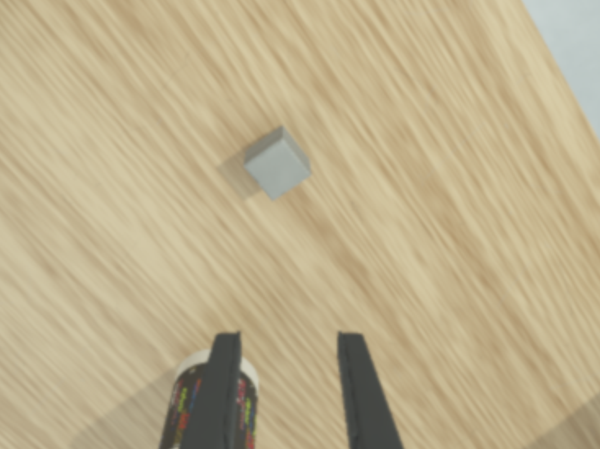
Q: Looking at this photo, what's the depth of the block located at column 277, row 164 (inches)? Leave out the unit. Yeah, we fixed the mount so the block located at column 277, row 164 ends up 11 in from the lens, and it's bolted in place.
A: 11
